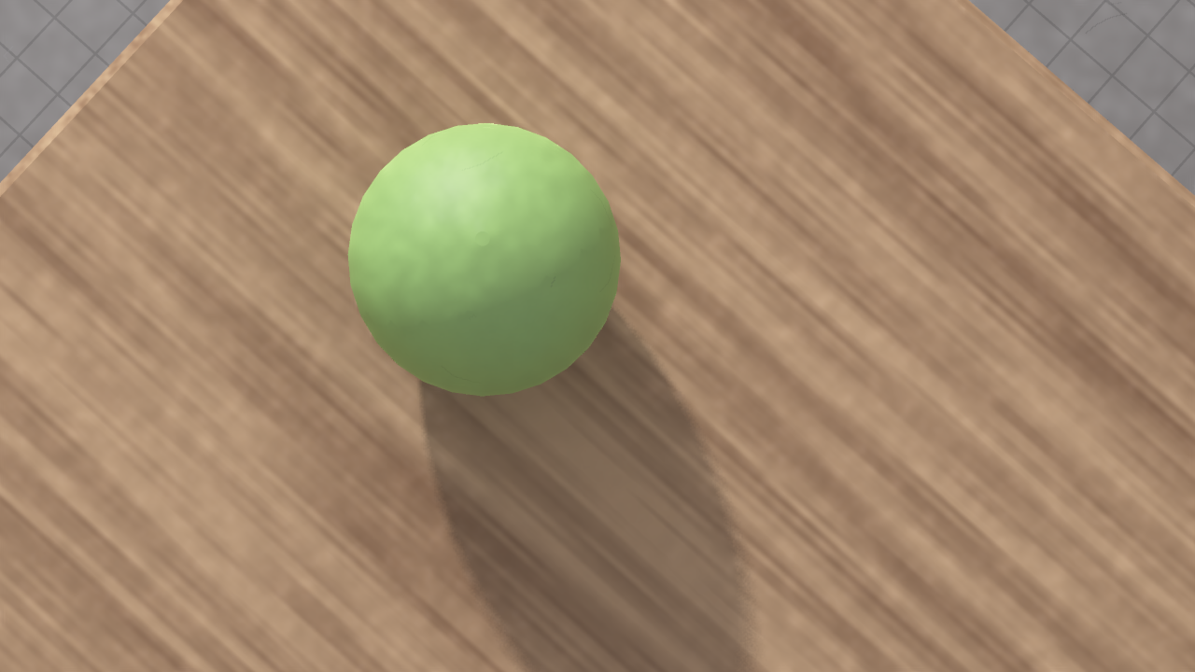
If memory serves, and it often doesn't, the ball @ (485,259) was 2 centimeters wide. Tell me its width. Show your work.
Depth ~ 42.6 cm
Edge pixels: (350, 241), (618, 277)
Apparent span = sqrt((618 - 350)**2 + (277 - 241)**2) = 270 px
Focal length ~ 2960 px
Actual span = depth * apparent span / focal length = 42.6 * 270 / 2960 = 3.9 cm
